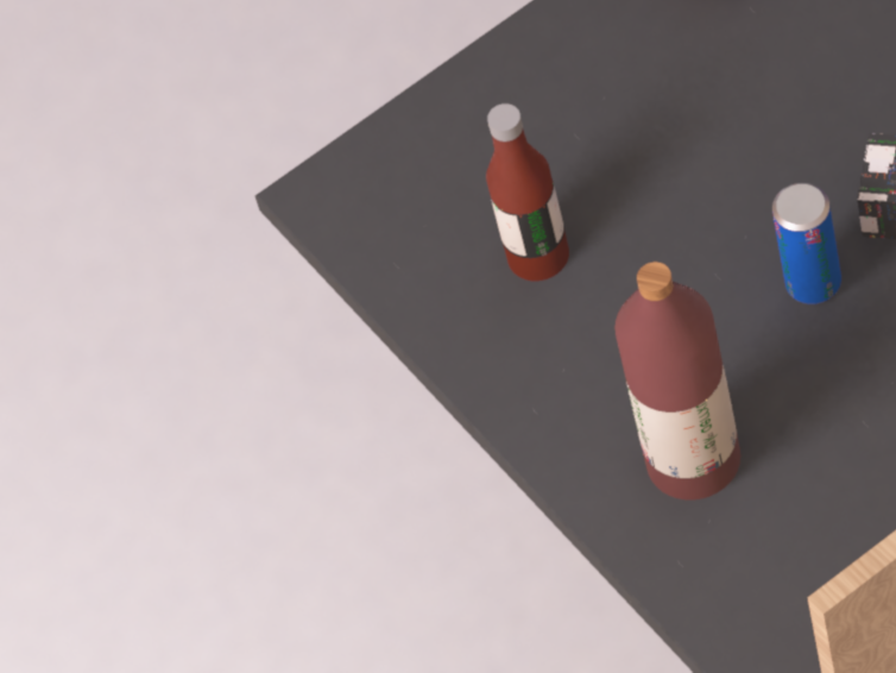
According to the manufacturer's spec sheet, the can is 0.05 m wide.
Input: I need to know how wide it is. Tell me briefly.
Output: According to the information above, 0.05 m.
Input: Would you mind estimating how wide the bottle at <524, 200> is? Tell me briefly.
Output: 0.06 m wide.
